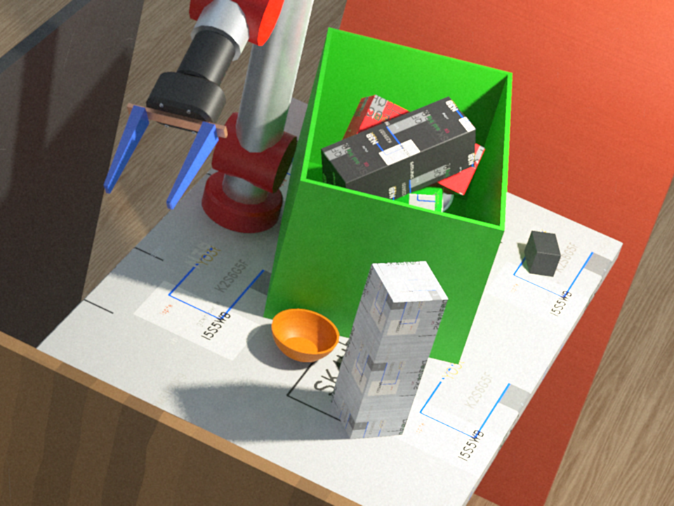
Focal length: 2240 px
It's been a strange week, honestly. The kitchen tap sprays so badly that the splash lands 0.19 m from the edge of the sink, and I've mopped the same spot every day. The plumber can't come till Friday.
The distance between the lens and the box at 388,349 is 2.65 m.
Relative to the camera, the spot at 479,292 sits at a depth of 2.83 m.
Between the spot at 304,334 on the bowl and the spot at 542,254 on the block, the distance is 0.4 m.
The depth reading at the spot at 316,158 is 3.18 m.
